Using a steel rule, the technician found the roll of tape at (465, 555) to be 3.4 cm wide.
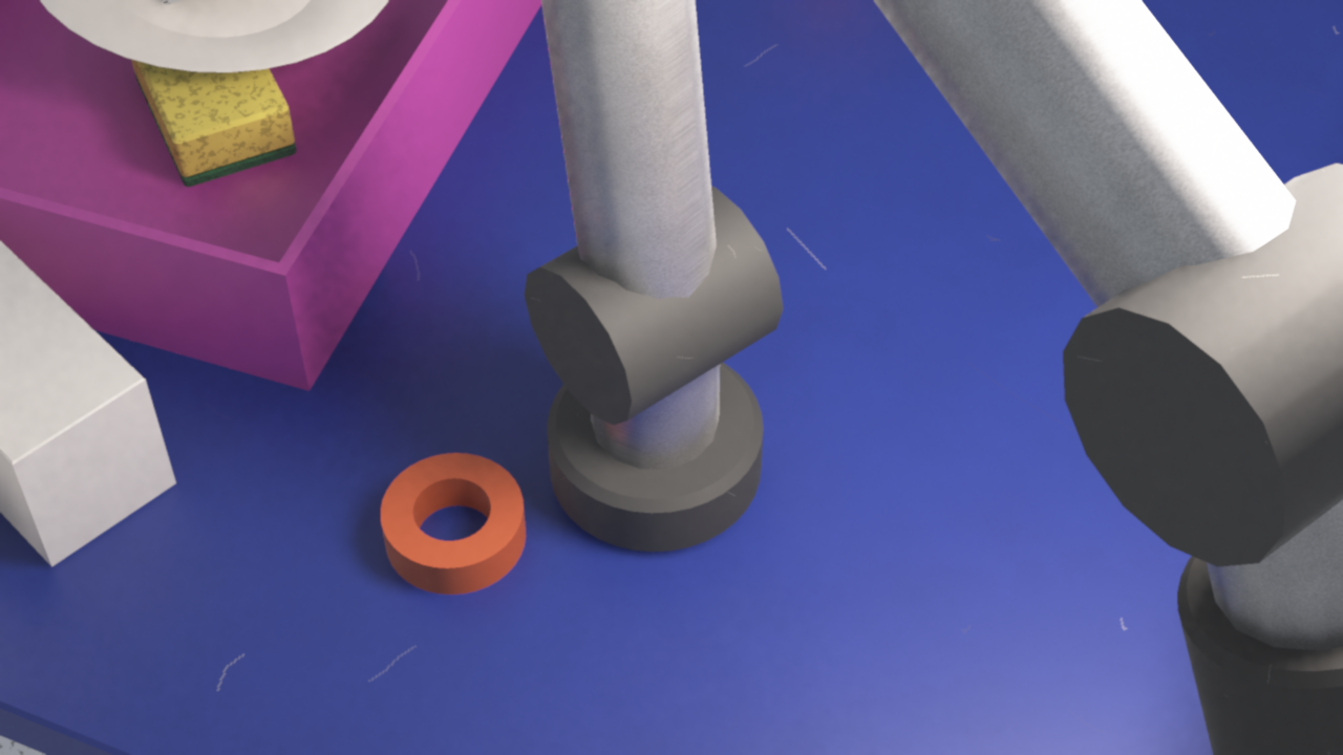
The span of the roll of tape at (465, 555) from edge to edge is 3.4 cm.
